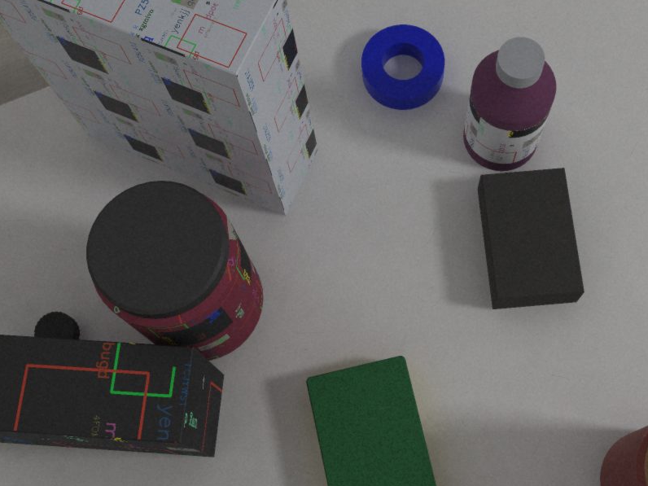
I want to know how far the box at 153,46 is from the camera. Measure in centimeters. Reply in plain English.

Along the camera's viewing axis, the box at 153,46 is 48.9 centimetres out.

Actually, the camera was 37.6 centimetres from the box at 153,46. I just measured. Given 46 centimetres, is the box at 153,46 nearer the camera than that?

Yep

